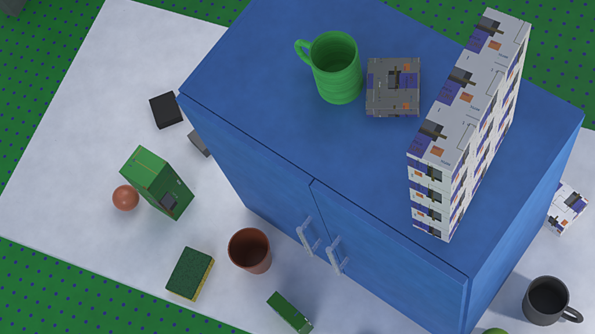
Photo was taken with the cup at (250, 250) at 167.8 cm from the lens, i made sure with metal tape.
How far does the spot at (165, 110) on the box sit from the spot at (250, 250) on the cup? The vector from the spot at (250, 250) on the cup to the spot at (165, 110) on the box has a length of 37.6 cm.
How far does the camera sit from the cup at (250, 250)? Seen from the camera, the cup at (250, 250) lies at a depth of 167.8 cm.
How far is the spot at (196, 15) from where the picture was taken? The spot at (196, 15) has a depth from the camera of 267.6 cm.
